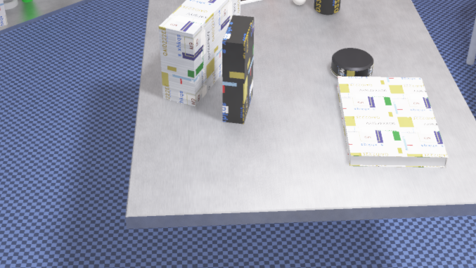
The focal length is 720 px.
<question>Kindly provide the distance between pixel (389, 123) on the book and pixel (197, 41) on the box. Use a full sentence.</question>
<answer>The straight-line distance between pixel (389, 123) on the book and pixel (197, 41) on the box is 0.38 m.</answer>
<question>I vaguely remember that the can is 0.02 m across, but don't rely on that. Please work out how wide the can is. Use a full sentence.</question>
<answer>Width-wise, the can comes in at 0.09 m.</answer>
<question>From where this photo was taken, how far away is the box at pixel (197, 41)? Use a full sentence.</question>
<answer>The box at pixel (197, 41) sits 1.31 m from the camera.</answer>
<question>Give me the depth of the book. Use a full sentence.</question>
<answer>In camera coordinates, the book has a depth of 1.3 m.</answer>
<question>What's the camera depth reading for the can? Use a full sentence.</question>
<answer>In camera coordinates, the can has a depth of 1.45 m.</answer>
